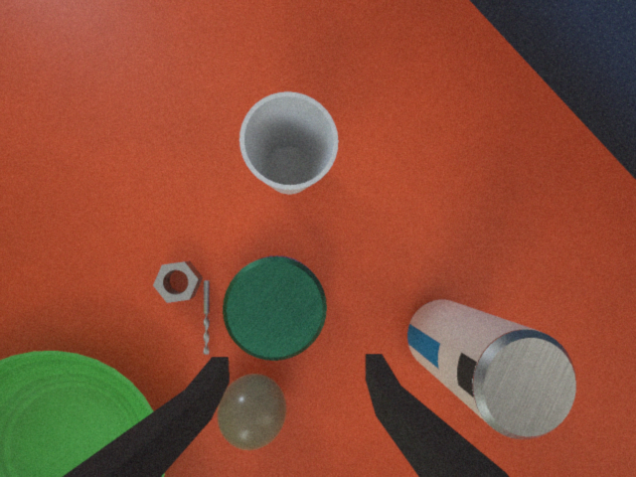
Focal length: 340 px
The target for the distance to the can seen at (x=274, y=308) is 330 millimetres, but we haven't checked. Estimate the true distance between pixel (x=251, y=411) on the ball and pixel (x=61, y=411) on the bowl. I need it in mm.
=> Roughly 173 millimetres.
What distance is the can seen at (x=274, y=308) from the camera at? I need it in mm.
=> The camera is 277 millimetres from the can seen at (x=274, y=308).
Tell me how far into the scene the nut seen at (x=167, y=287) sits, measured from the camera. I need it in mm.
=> Around 294 millimetres.
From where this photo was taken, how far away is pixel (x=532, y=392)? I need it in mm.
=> About 203 millimetres.
